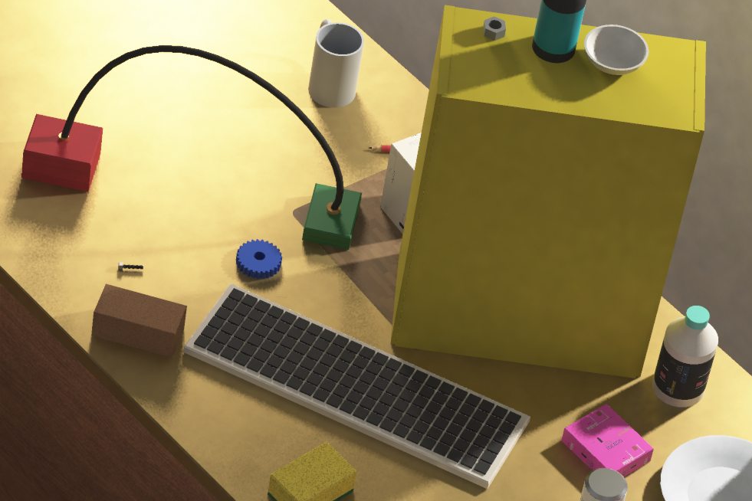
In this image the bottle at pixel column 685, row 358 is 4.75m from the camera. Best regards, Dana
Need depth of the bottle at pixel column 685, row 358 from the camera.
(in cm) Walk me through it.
Depth = 475.0 cm (from the question)
So the depth is 475.0 cm.
